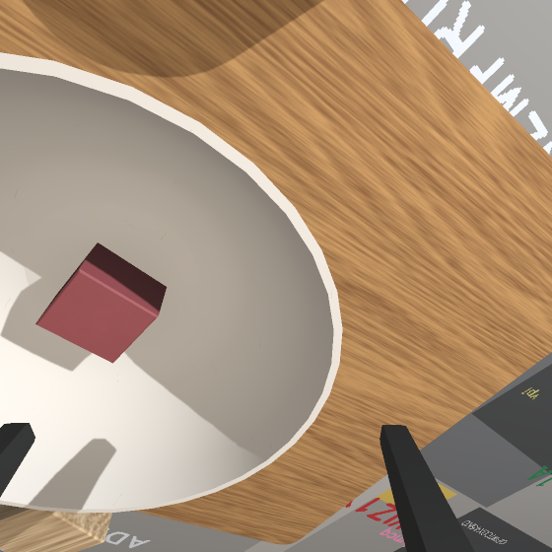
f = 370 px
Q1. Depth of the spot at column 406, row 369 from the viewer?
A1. 22.4 centimetres

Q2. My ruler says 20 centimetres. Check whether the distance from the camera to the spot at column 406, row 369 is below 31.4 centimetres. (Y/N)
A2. Y

